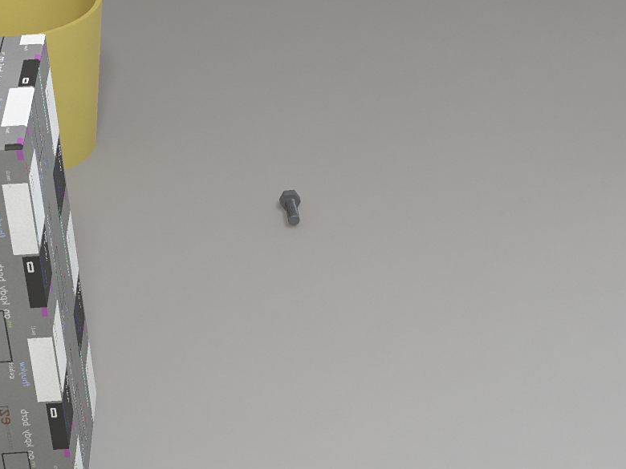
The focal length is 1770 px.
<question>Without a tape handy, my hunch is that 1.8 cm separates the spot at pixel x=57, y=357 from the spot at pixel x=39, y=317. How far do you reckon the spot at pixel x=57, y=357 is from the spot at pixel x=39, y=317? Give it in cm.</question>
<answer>About 2.3 cm</answer>
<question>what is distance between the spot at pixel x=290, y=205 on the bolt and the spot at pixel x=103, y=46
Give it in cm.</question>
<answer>About 24.3 cm</answer>
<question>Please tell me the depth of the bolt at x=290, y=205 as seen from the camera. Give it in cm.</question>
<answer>About 90.2 cm</answer>
